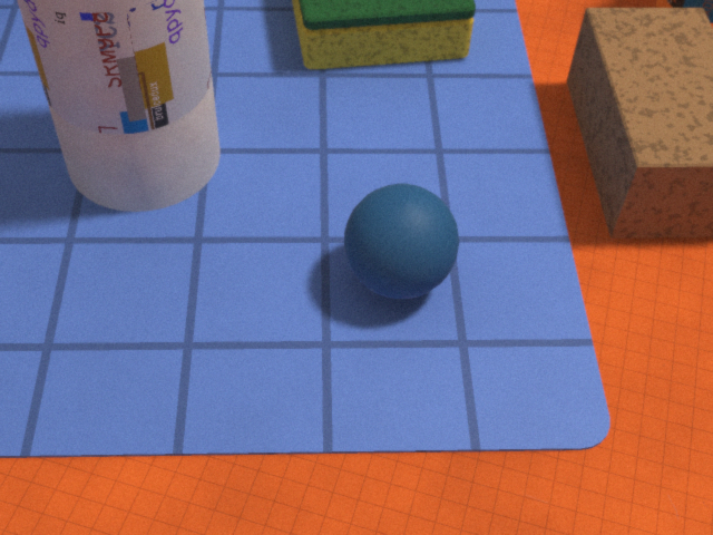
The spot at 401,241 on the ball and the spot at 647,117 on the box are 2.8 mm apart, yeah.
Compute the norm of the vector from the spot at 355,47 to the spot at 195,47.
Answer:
102 mm.
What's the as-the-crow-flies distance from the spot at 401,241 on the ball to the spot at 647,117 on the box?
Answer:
Roughly 109 mm. The 2.8 mm figure must have the wrong number or unit.
